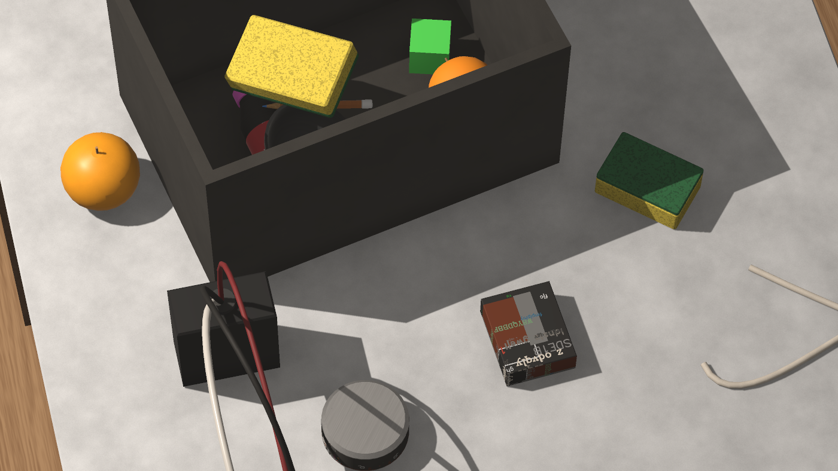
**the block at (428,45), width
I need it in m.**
~0.04 m

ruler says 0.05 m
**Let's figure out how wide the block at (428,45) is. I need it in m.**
0.05 m

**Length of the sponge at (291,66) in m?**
~0.15 m

